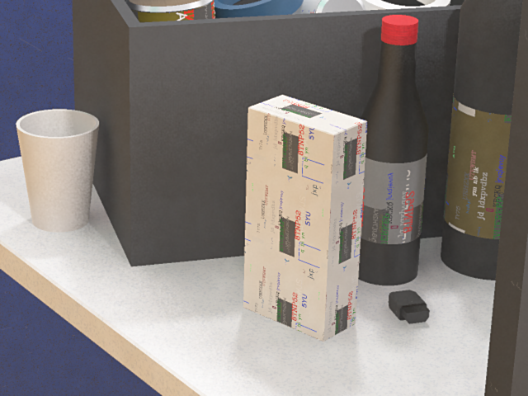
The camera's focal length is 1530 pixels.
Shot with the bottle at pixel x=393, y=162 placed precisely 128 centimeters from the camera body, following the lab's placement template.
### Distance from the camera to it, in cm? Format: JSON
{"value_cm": 128}

